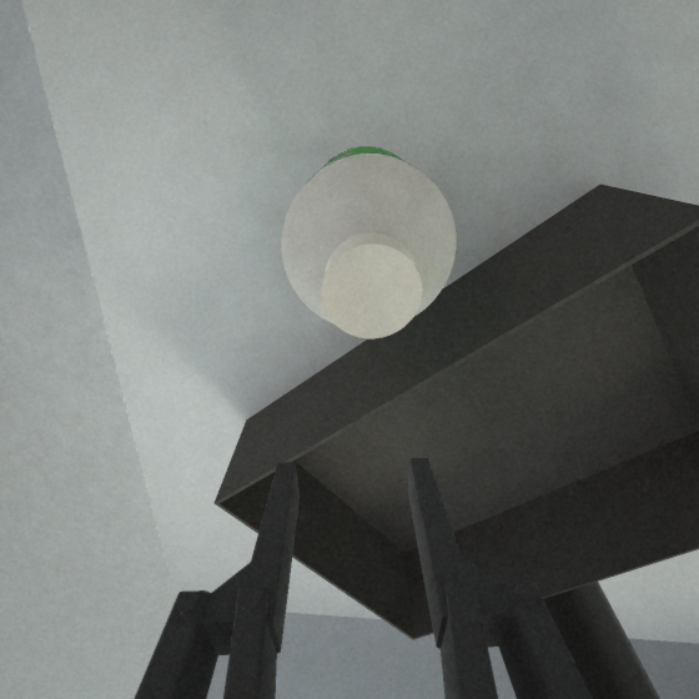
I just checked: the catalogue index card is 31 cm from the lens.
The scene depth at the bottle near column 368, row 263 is 11 cm.
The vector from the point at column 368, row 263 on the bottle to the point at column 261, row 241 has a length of 16 cm.
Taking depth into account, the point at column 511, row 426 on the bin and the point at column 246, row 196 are 27 cm apart.
